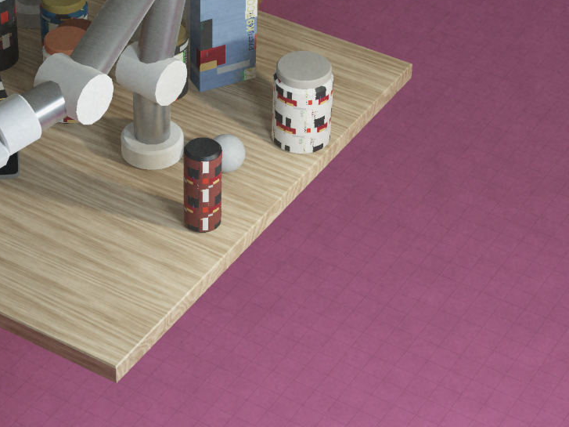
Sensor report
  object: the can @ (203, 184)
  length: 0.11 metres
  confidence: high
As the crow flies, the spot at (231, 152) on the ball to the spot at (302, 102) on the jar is 0.1 metres.
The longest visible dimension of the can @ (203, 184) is 0.11 metres.
